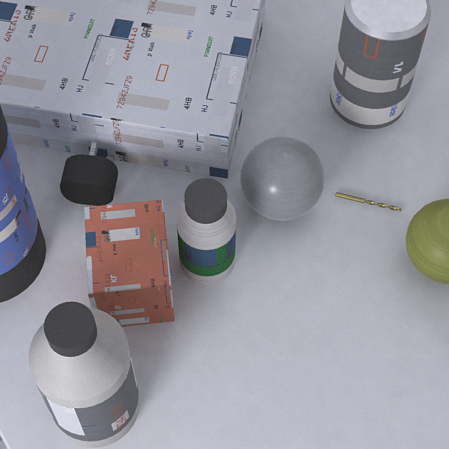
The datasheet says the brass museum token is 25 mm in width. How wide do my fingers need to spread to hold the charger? 42 mm
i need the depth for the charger 716 mm
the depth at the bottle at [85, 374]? 551 mm
